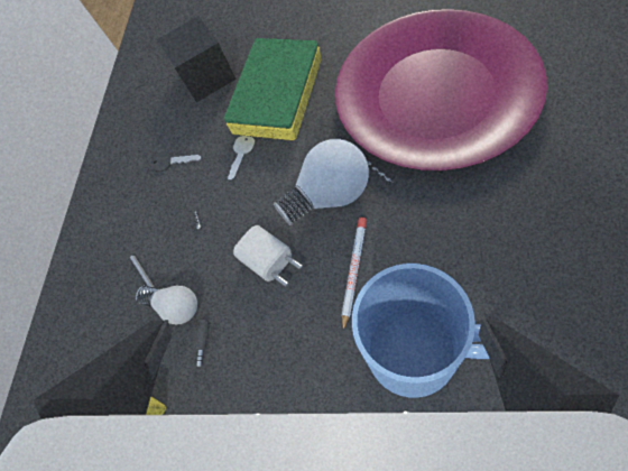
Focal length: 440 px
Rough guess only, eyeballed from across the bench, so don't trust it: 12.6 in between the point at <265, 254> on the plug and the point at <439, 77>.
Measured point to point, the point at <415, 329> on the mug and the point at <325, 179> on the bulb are 5.5 in apart.
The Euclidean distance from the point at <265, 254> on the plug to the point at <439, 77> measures 9.9 in.
